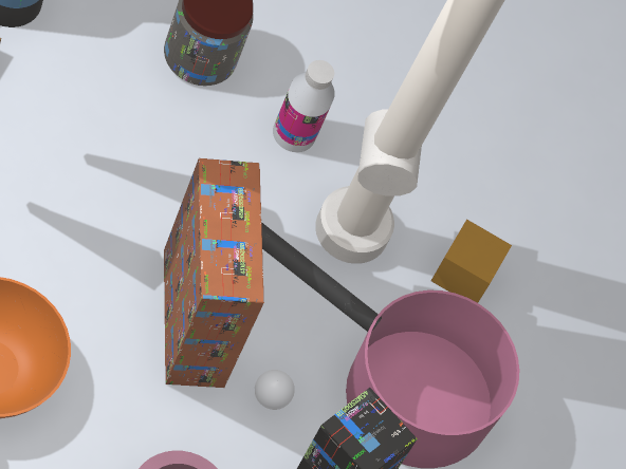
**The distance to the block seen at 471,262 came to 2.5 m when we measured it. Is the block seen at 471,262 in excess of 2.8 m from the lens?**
No

